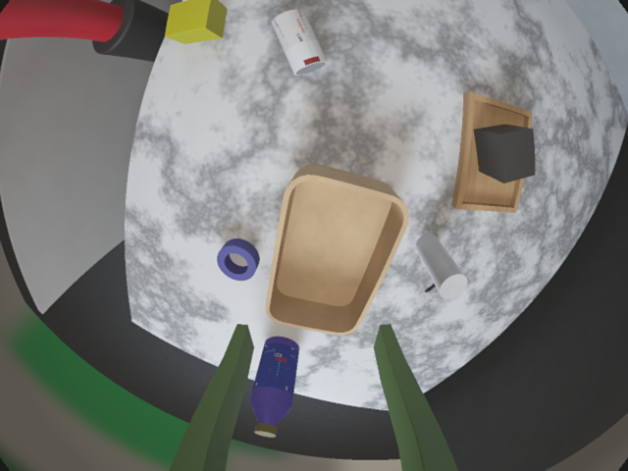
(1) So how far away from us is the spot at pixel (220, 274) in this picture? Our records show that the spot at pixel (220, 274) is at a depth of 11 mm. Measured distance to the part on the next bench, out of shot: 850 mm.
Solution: About 322 mm, going by the photo. Is 11 mm a typo?
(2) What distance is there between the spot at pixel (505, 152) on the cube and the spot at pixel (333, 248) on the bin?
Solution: About 222 mm.
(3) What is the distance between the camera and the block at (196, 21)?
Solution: Maybe 141 mm.
